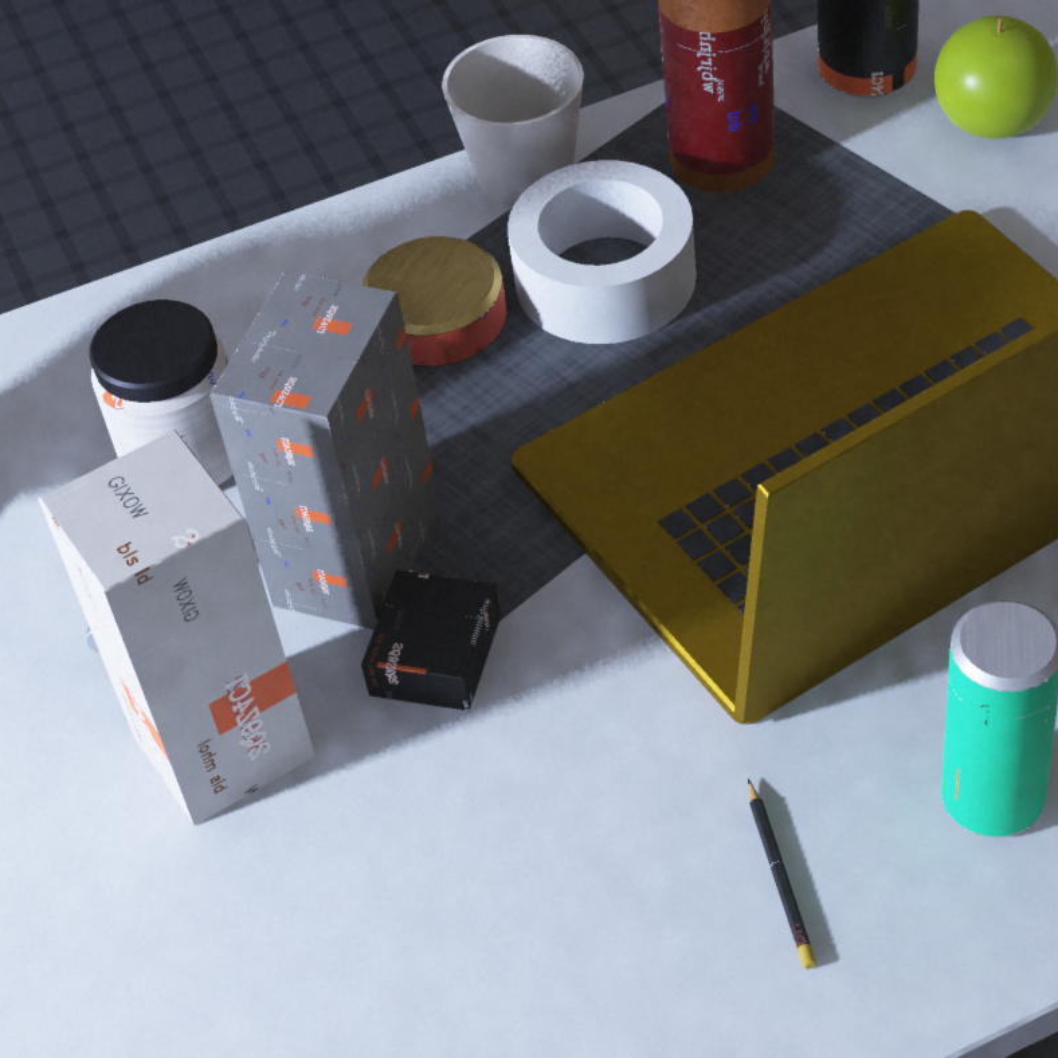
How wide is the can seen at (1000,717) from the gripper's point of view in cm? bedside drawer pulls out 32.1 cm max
around 5.1 cm
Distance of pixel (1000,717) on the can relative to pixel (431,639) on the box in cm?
around 31.9 cm
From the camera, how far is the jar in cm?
around 128.1 cm
